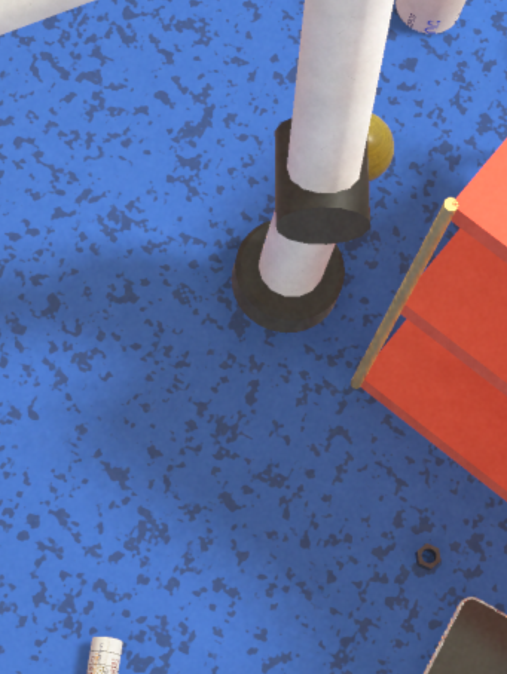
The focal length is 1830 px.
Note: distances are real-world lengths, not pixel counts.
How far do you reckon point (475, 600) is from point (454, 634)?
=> 29 mm
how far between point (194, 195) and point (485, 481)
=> 309 mm
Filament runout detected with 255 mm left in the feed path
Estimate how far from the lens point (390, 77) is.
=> 1446 mm
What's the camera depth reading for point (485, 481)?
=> 1336 mm
